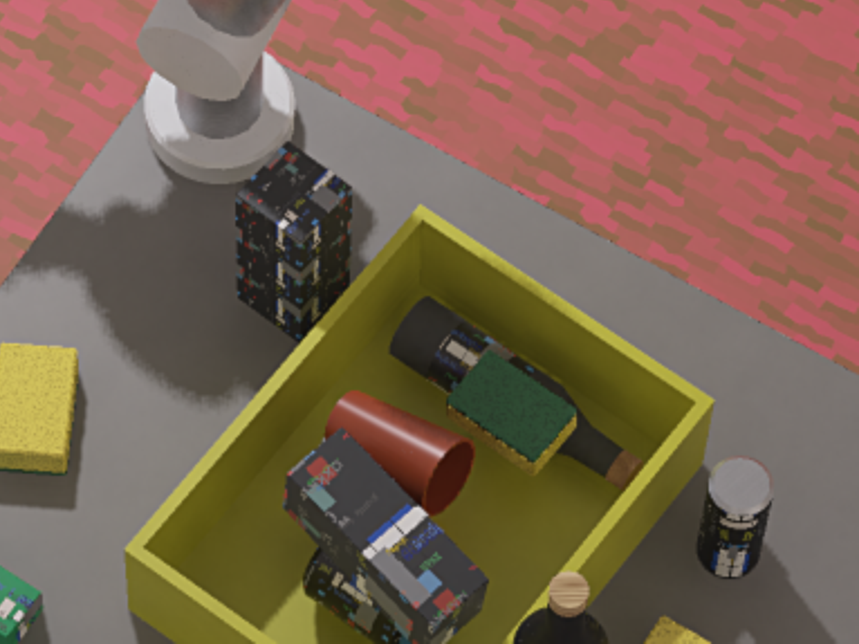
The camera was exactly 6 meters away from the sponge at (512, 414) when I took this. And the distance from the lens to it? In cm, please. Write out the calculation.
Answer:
Depth ≈ 600.0 cm (given)
No estimate is needed, so the answer is 600.0 cm.
